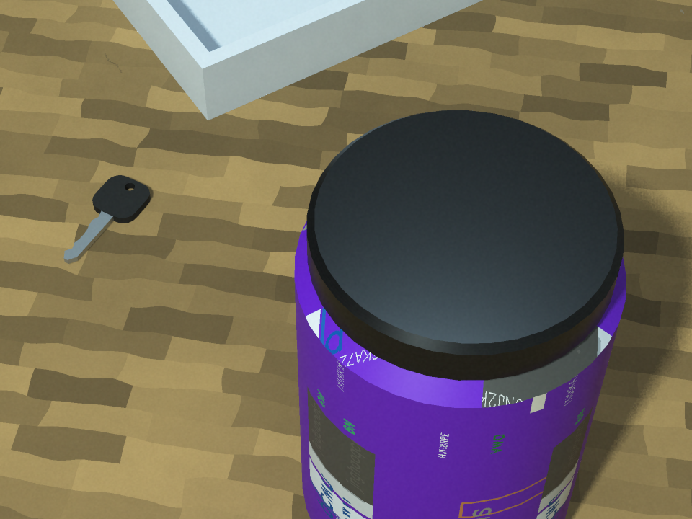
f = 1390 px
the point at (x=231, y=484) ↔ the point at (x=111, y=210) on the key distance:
5 inches
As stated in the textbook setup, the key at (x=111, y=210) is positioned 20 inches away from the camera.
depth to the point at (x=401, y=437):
13 inches
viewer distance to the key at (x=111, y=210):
20 inches
